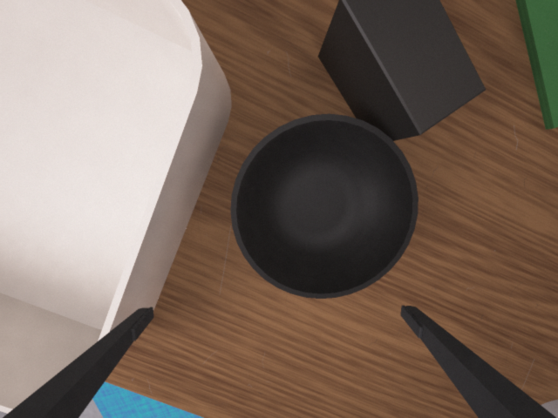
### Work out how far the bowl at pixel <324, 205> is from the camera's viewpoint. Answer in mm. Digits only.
156

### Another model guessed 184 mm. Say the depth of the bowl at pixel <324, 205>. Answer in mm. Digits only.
156

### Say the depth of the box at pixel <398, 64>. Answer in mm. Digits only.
97

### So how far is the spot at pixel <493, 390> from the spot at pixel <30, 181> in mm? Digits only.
239

